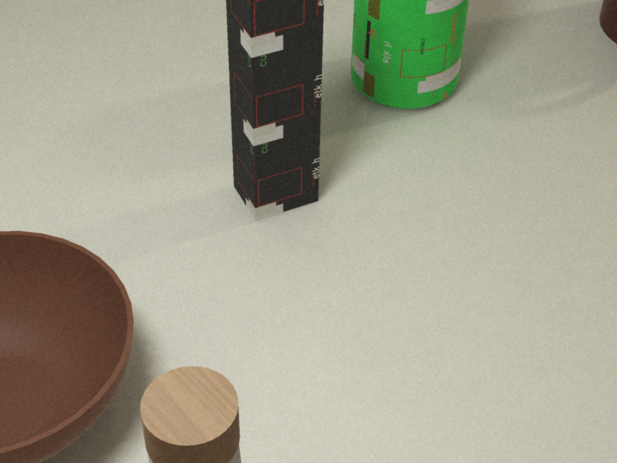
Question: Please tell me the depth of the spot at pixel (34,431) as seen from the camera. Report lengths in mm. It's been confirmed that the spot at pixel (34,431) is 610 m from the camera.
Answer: About 607mm, going by the photo. Is 610 m a typo?

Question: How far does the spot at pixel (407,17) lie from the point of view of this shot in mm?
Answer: About 758mm

